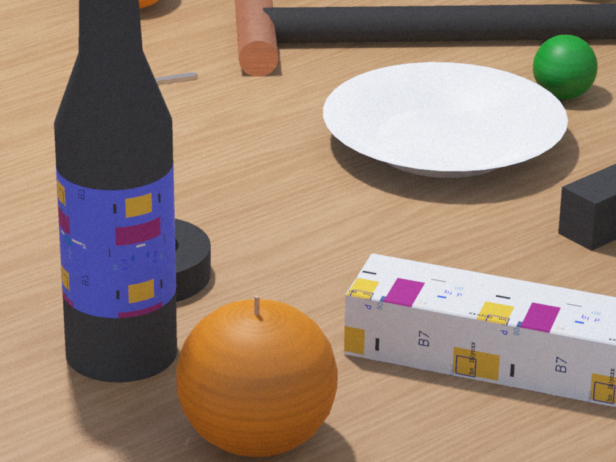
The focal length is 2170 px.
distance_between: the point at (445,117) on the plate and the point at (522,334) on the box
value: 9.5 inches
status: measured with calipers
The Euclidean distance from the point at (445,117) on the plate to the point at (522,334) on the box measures 9.5 inches.
